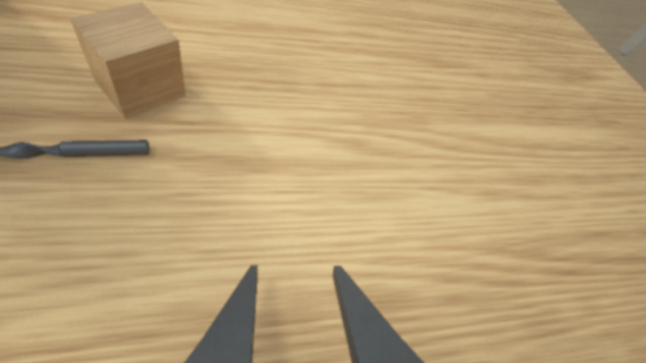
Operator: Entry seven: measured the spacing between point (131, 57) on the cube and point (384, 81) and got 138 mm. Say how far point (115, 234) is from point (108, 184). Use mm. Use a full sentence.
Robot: Taking depth into account, point (115, 234) and point (108, 184) are 23 mm apart.
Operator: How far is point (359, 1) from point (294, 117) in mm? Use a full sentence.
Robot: Measured point to point, point (359, 1) and point (294, 117) are 138 mm apart.
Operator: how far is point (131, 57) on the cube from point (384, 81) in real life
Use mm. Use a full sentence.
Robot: The direct distance between point (131, 57) on the cube and point (384, 81) works out to 138 mm.
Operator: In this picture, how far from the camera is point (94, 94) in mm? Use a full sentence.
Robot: The camera sees point (94, 94) at a depth of 143 mm.
